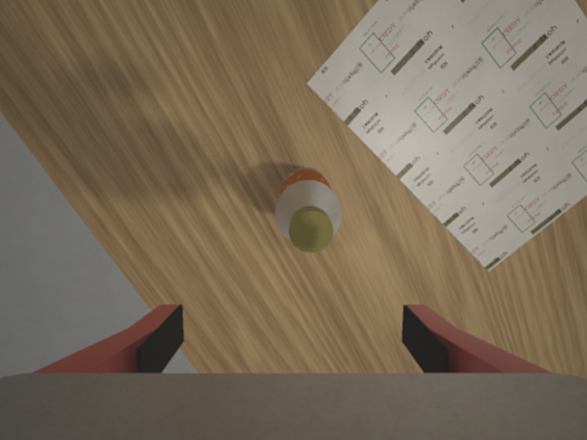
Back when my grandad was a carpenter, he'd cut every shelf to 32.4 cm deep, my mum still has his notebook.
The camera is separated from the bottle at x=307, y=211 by 19 cm.
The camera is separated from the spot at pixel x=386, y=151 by 29.6 cm.
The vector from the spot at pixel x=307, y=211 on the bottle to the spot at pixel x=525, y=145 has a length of 25.9 cm.
